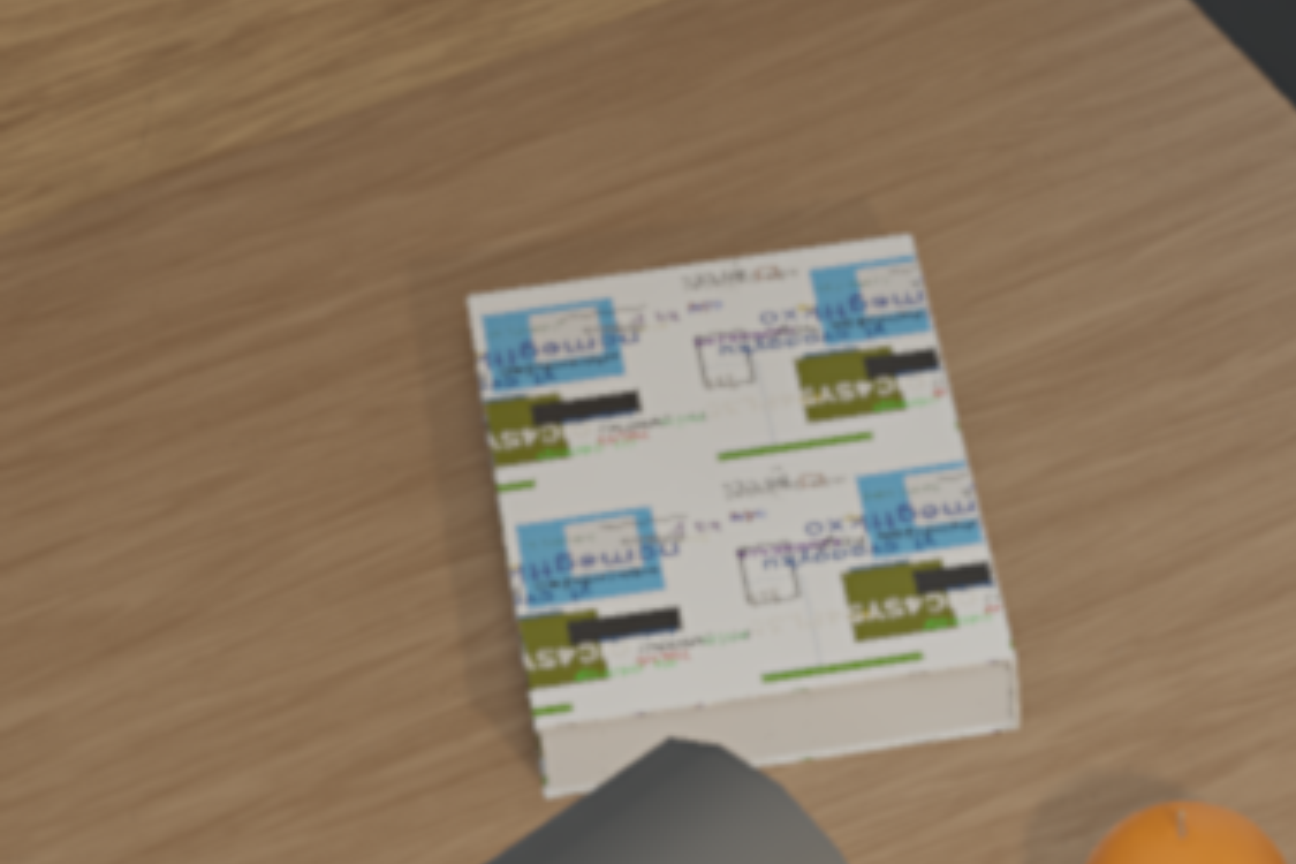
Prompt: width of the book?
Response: 0.16 m

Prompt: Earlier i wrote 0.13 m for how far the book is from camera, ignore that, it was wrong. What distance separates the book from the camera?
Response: 2.24 m

